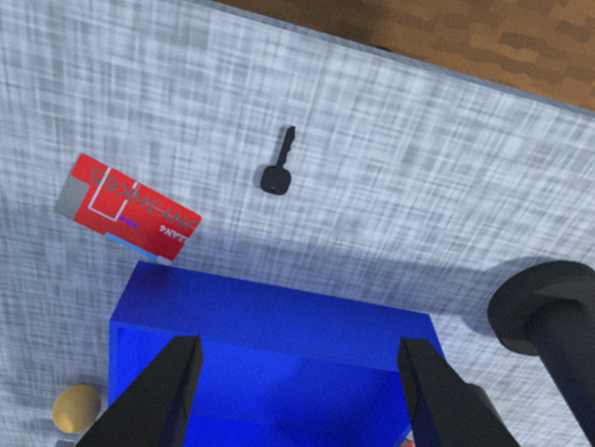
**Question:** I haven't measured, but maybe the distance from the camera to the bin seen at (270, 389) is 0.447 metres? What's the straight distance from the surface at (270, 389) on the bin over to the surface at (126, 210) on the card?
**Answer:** 0.221 metres.

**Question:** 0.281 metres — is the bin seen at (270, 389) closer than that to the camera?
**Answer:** No.

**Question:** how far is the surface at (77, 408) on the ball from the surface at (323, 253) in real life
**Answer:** 0.259 metres.

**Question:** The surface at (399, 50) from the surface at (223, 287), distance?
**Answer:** 0.847 metres.

